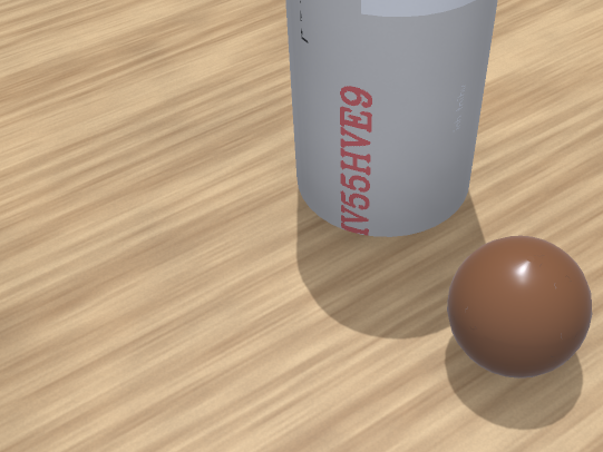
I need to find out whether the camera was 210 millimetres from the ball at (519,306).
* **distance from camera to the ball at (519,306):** 203 millimetres
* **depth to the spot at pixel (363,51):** 214 millimetres
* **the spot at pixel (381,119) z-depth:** 229 millimetres
